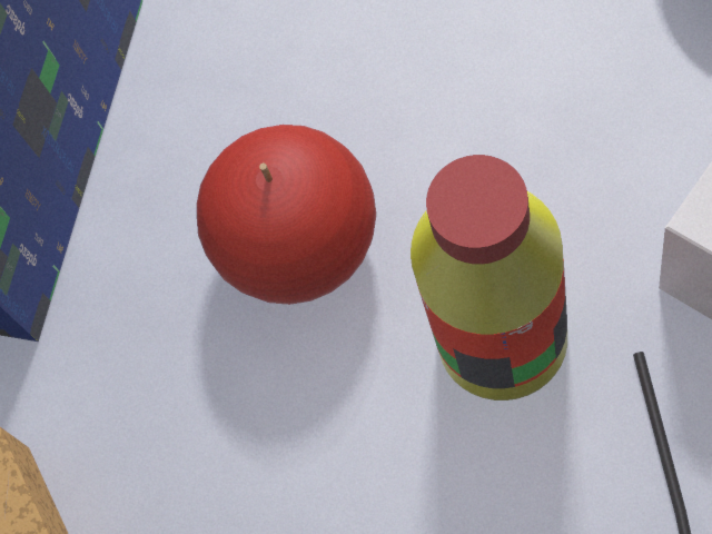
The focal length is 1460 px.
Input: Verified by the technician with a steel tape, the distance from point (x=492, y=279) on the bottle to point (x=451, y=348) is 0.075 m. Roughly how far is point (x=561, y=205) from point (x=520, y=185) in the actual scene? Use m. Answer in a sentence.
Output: I get 0.17 meters.
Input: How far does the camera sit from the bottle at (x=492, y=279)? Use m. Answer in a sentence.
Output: That's 0.566 meters.
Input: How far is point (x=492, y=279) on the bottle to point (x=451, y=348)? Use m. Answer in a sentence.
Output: It comes to 0.075 meters.
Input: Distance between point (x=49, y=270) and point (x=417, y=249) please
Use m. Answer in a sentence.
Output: I get 0.227 meters.
